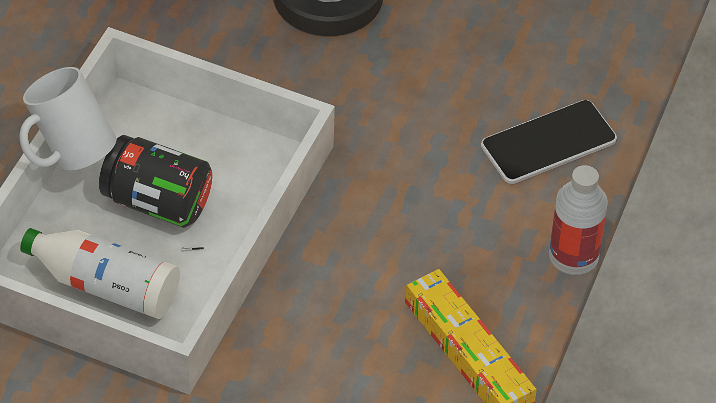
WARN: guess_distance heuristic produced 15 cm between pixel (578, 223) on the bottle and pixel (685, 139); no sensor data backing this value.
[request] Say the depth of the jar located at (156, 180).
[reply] 319 cm
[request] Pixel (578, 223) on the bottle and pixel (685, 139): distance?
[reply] 113 cm
